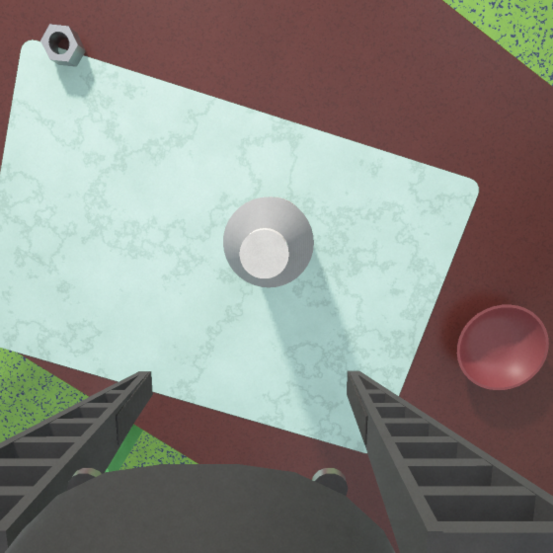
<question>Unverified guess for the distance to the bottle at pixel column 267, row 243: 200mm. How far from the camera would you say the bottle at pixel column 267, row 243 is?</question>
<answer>About 249mm.</answer>
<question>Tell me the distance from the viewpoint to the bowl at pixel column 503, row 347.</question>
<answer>The bowl at pixel column 503, row 347 sits about 467mm away.</answer>
